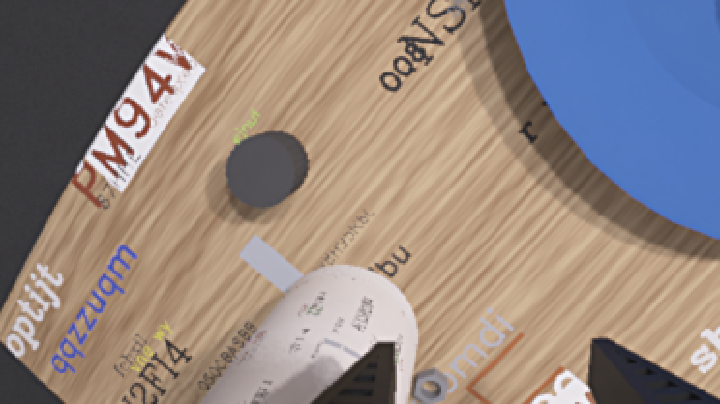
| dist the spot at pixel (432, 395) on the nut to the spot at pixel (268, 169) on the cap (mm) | 115 |
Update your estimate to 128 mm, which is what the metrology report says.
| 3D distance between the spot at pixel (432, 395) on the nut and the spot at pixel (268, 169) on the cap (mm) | 128 |
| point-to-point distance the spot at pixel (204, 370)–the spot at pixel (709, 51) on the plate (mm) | 278 |
